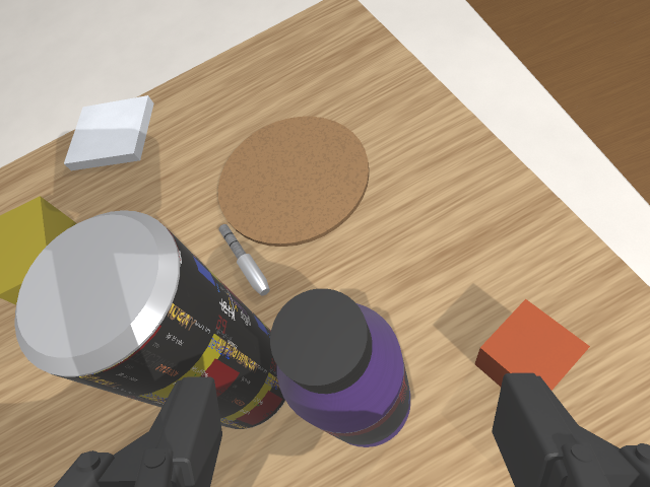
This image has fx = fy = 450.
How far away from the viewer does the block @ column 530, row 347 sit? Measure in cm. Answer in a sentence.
That's 19.6 cm.
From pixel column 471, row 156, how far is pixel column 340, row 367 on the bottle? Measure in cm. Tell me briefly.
About 19.9 cm.
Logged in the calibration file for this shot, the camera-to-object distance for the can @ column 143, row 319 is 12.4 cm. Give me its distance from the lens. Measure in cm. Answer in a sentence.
That's 12.4 cm.
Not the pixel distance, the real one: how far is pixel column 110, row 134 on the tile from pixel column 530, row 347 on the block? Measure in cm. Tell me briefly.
32.7 cm
